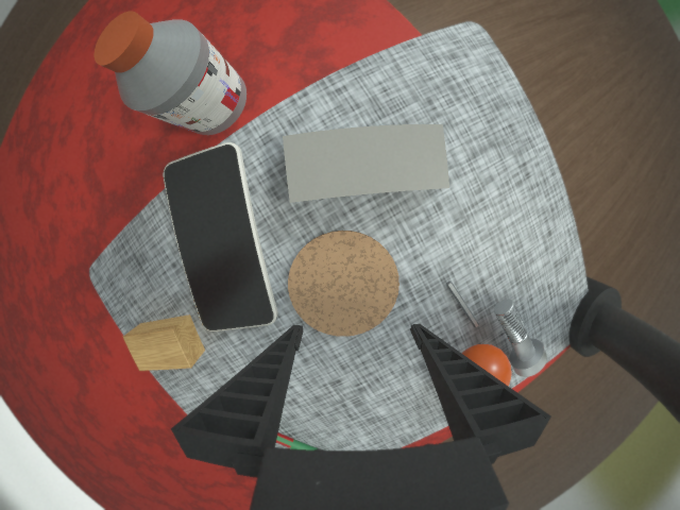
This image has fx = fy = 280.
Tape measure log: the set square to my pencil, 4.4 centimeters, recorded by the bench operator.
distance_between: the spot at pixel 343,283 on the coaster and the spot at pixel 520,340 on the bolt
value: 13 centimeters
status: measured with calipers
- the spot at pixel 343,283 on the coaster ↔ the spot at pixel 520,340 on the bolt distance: 13 centimeters
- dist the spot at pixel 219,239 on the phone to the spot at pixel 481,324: 18.6 centimeters
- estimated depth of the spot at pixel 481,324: 17.8 centimeters
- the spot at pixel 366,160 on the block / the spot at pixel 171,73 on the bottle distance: 9.9 centimeters
